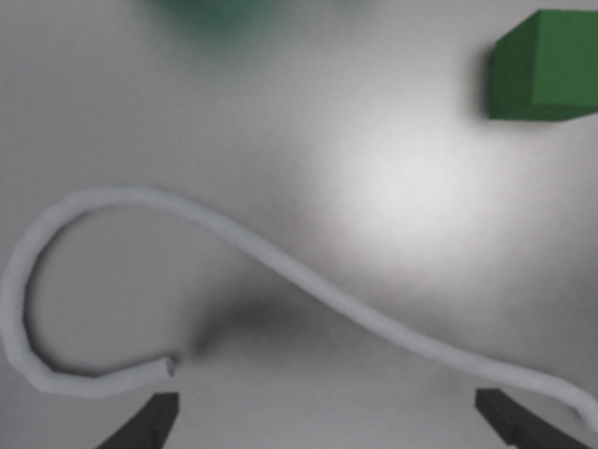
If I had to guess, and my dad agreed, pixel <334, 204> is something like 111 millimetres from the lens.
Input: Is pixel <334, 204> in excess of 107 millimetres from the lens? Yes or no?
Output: yes
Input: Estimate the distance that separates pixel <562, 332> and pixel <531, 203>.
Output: 47 millimetres
